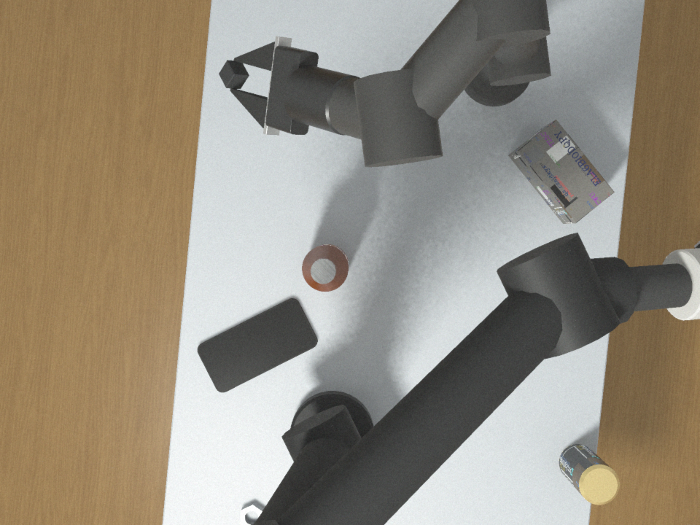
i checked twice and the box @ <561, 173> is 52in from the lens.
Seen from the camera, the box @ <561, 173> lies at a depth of 52in.
